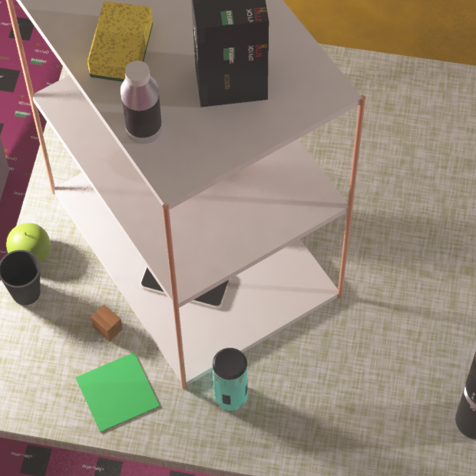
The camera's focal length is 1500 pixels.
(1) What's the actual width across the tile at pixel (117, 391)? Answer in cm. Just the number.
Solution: 10
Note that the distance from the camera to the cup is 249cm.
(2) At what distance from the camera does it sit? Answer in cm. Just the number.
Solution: 249
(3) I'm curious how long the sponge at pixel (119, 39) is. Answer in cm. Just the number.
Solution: 11
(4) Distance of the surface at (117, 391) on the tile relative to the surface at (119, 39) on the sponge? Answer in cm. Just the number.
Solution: 66
